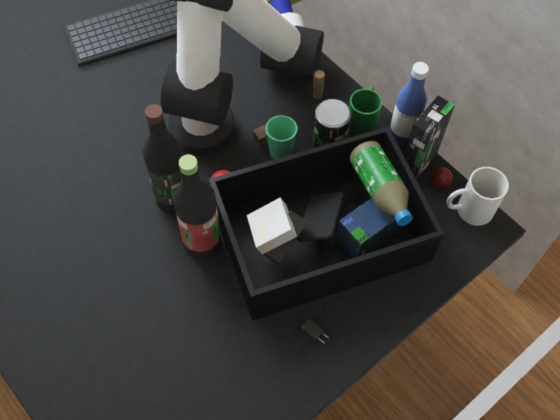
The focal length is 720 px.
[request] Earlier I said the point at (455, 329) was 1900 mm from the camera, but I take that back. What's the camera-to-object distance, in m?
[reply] The point at (455, 329) sits about 2.16 meters away.
